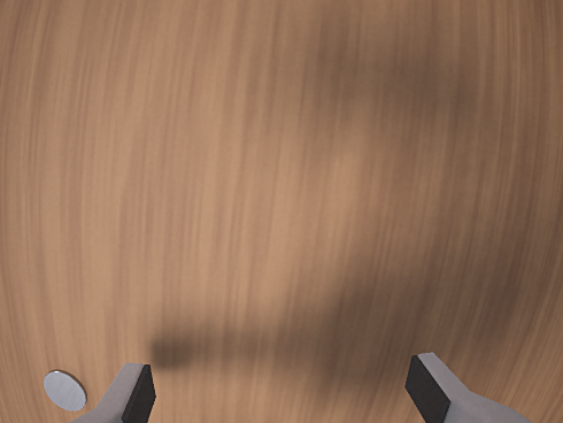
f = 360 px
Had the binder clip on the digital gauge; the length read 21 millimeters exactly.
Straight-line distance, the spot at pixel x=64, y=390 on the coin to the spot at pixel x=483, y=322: 168 millimeters.
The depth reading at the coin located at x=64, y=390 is 110 millimeters.
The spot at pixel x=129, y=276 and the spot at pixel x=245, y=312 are 40 millimeters apart.
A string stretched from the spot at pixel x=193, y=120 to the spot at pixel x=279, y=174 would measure 31 millimeters.
